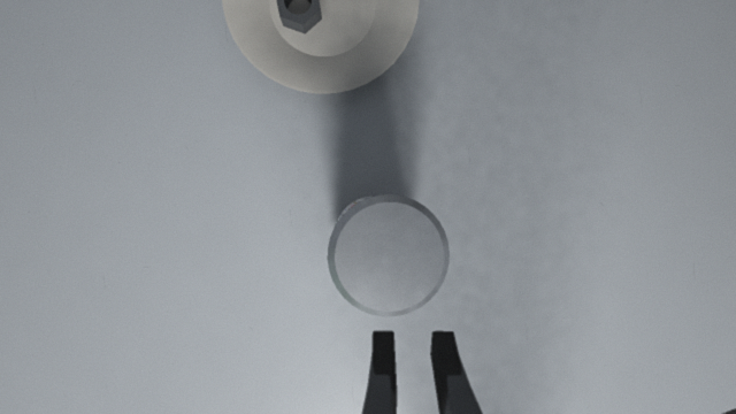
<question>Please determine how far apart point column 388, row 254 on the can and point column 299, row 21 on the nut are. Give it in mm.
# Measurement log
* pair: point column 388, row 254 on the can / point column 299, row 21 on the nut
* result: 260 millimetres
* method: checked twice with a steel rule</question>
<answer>260 millimetres</answer>
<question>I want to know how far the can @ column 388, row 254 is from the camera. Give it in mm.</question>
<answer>263 millimetres</answer>
